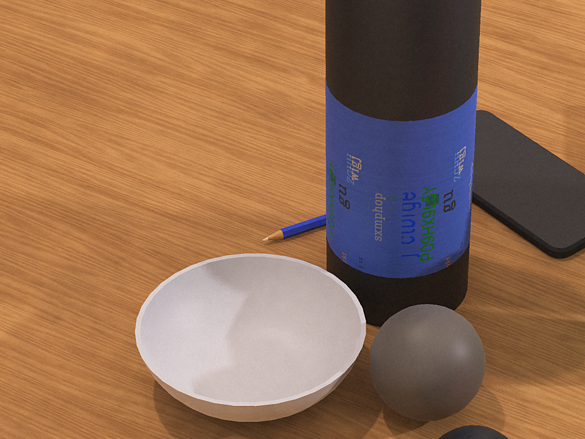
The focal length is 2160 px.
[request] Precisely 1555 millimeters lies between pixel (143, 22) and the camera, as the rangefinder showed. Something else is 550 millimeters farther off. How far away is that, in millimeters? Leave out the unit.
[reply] 2105
